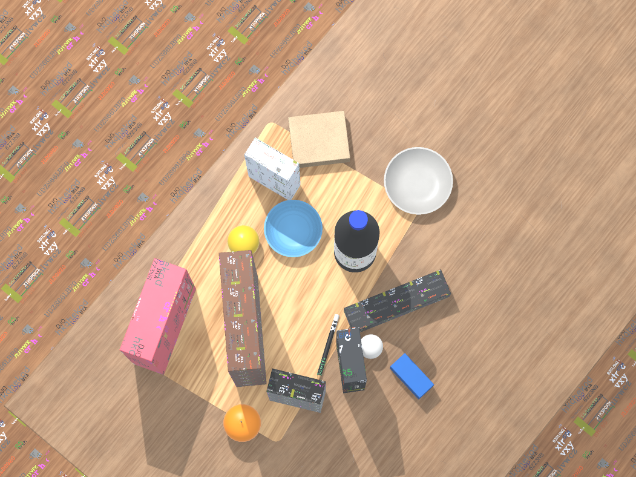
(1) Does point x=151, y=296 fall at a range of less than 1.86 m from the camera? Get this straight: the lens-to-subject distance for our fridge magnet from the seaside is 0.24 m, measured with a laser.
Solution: Nope
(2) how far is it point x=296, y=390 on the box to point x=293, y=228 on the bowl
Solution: Looks like 0.35 m.
